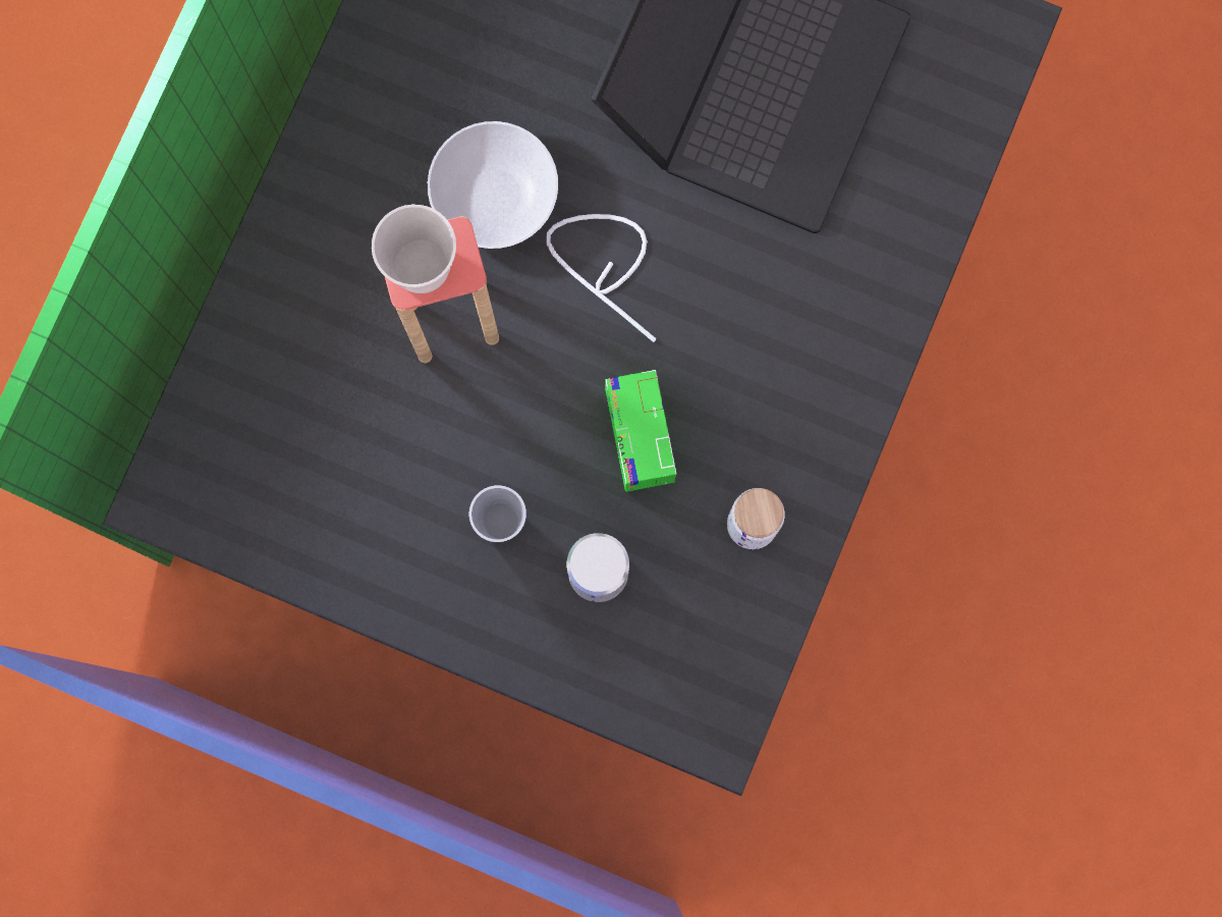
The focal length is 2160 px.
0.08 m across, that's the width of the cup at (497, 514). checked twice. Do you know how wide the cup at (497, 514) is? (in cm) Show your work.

Physical size ~ 8.0 cm (from the question)
Answer: 8.0 cm
